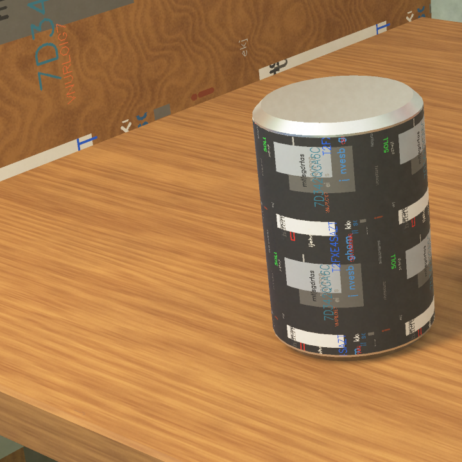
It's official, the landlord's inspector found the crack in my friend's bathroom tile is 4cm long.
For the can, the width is 7.2cm.
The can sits 64.4cm from the camera.
